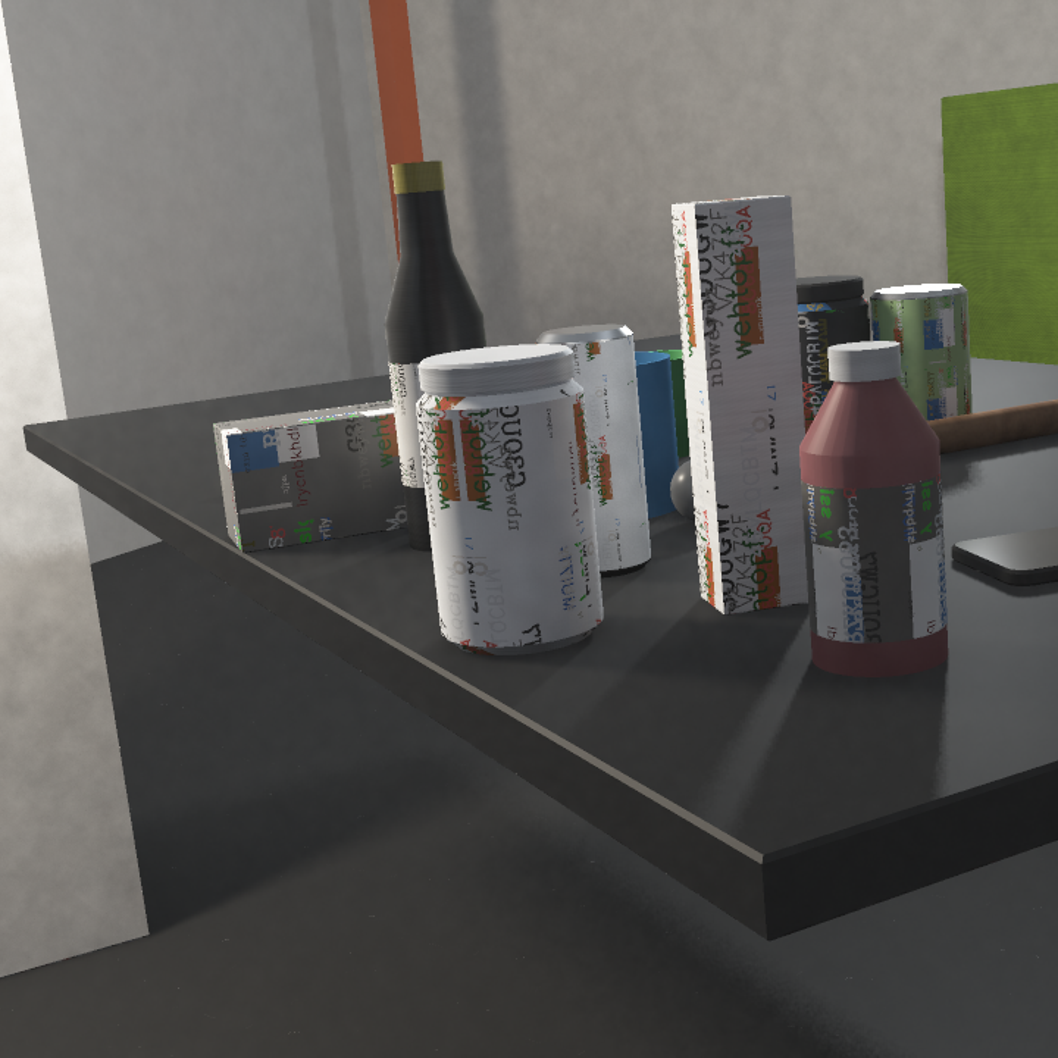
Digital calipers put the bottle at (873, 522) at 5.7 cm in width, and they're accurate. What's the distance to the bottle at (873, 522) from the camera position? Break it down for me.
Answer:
True span ≈ 5.7 cm (given)
Endpoints: (802, 512), (940, 505)
Apparent span = √((940 − 802)² + (512 − 505)²) = 138 px
Focal length ≈ 1620 px
Depth = focal length × true span / apparent span = 1620 × 5.7 / 138 = 66.9 cm
